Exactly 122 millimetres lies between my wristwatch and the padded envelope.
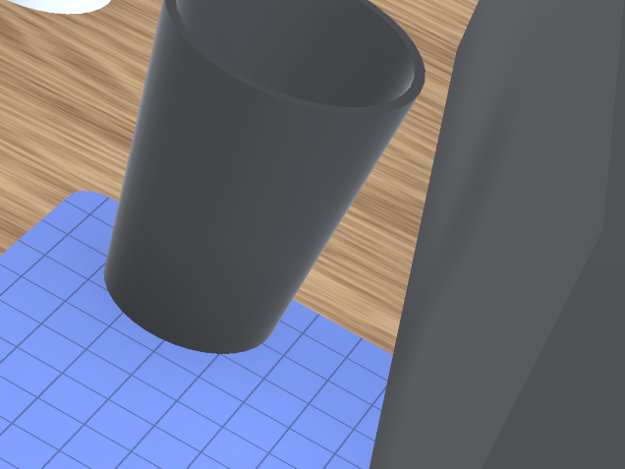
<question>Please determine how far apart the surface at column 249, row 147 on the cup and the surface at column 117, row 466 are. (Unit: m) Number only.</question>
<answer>0.085</answer>
